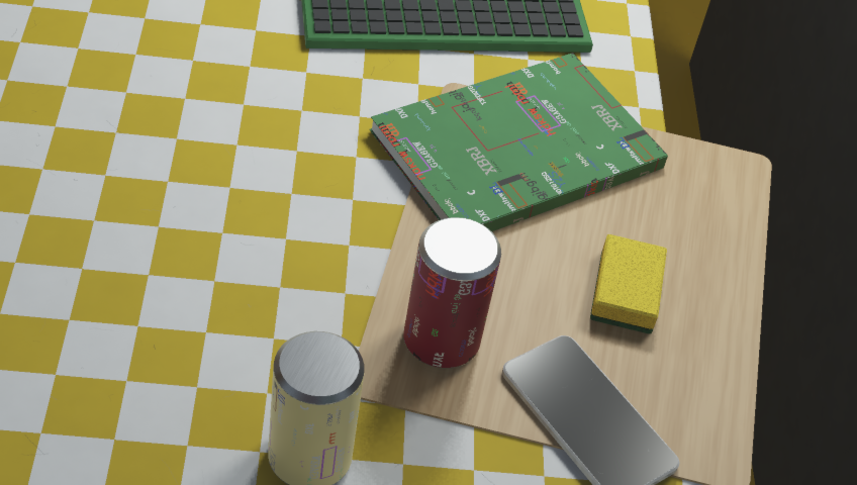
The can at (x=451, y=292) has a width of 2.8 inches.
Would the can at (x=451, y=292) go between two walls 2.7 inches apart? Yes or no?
No.
